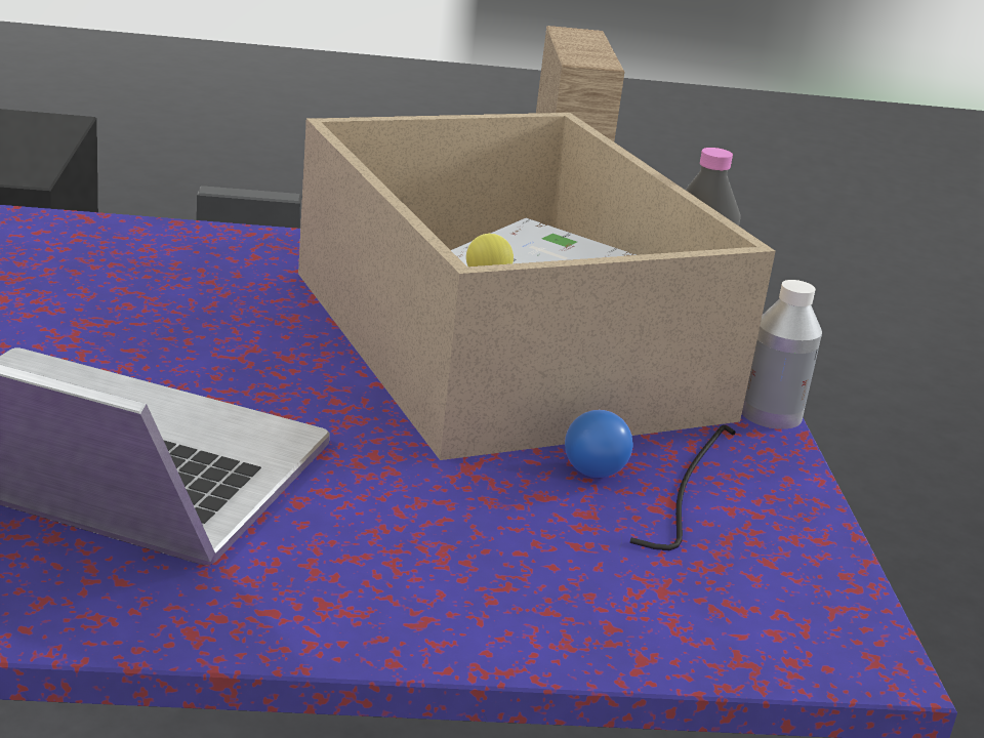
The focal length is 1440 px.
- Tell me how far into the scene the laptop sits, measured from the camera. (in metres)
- 0.942 m
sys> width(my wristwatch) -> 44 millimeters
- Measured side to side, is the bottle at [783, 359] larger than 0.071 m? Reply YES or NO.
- NO
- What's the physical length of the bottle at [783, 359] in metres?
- 0.138 m
